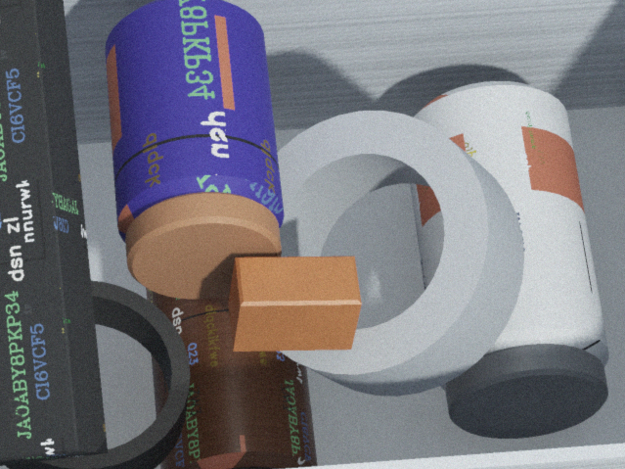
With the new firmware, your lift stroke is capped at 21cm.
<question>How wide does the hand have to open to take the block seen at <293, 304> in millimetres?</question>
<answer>55</answer>
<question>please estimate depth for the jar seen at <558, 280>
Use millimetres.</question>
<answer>1107</answer>
